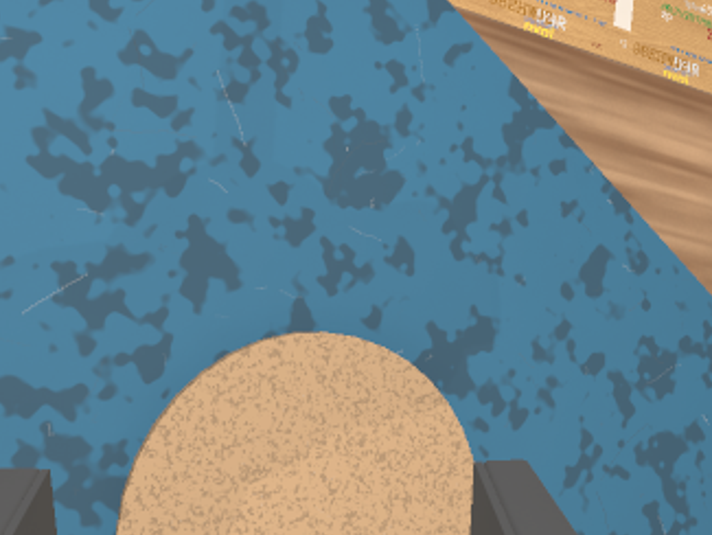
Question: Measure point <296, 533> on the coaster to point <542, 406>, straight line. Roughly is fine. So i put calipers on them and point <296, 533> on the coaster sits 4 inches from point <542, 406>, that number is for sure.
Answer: 4 inches

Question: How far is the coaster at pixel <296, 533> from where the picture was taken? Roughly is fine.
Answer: 9 inches

